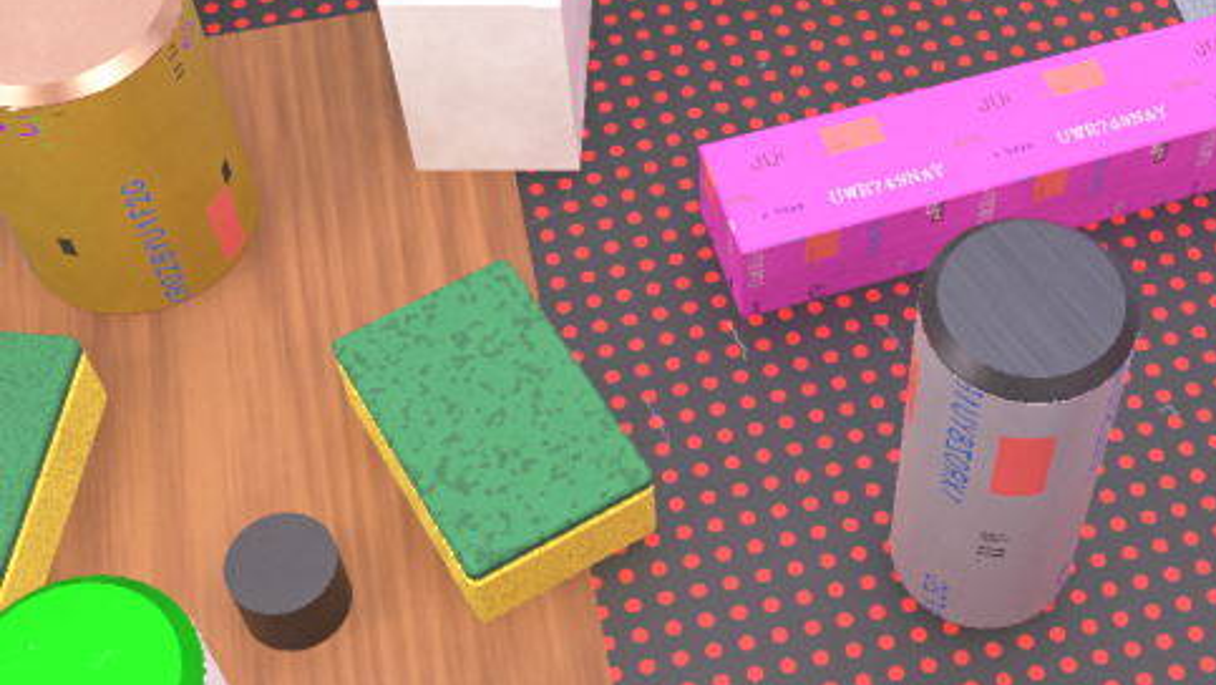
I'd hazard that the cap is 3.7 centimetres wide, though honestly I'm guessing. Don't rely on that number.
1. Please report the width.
The width across the cap works out to 3 centimetres.
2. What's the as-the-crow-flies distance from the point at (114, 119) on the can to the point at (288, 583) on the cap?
The segment joining the point at (114, 119) on the can and the point at (288, 583) on the cap has a length of 13.7 centimetres.
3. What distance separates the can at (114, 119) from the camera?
The depth at the can at (114, 119) is 54.8 centimetres.
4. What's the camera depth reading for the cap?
The cap is at a depth of 54.3 centimetres.
